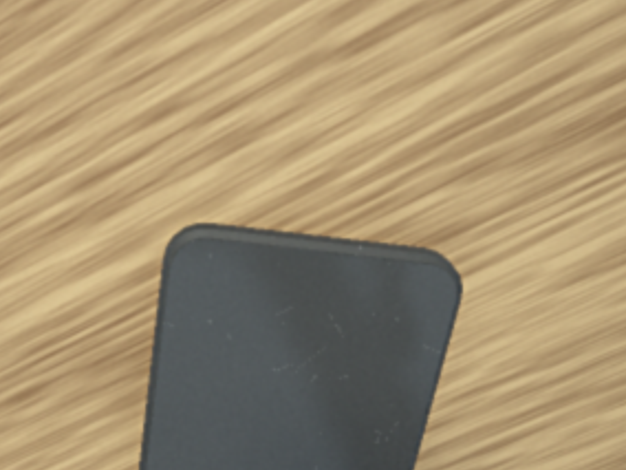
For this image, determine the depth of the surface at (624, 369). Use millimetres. 208
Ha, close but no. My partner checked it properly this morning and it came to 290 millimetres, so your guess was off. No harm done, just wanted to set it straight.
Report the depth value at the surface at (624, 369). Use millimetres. 290
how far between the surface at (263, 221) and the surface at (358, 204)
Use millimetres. 31
